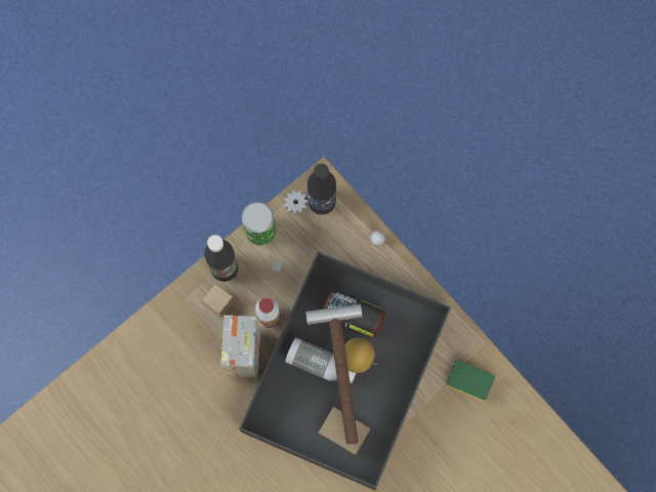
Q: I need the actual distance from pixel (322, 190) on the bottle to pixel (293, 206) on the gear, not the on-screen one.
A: 15 cm
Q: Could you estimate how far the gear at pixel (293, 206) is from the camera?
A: 273 cm
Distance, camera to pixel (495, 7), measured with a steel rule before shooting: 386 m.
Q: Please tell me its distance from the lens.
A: 386 m can't be right. It looks like about 386 cm.
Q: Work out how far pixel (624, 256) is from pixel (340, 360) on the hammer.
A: 141 cm
